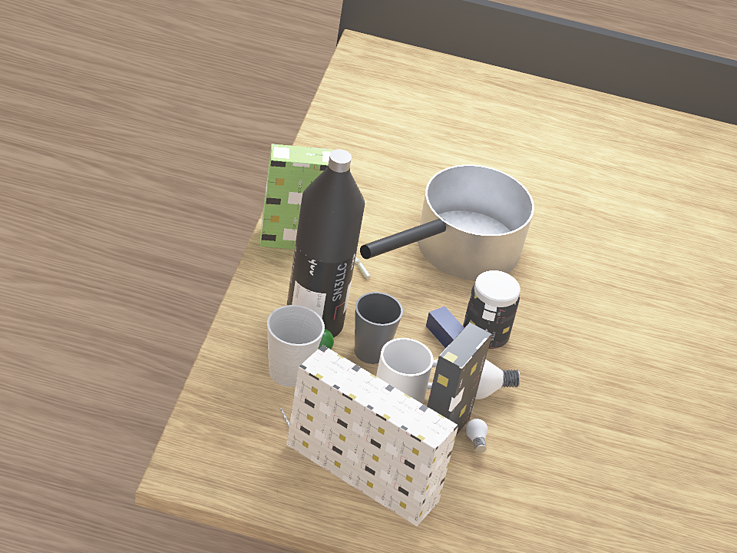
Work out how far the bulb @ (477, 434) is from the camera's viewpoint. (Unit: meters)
About 2.3 m
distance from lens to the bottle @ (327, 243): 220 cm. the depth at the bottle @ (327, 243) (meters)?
2.2 m
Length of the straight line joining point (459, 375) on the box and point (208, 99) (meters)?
About 2.13 m
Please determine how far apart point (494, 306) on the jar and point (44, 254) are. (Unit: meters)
About 1.57 m
